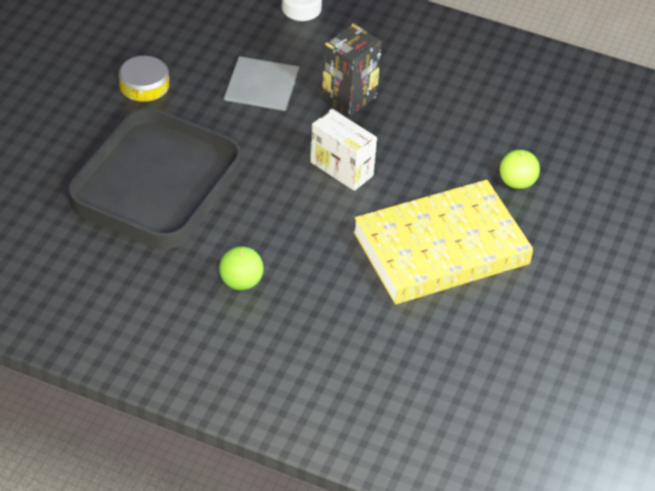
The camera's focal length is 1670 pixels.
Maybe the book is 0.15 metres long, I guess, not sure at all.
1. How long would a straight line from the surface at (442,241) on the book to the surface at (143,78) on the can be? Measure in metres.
0.61
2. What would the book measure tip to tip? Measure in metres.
0.24
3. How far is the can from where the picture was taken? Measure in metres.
2.84
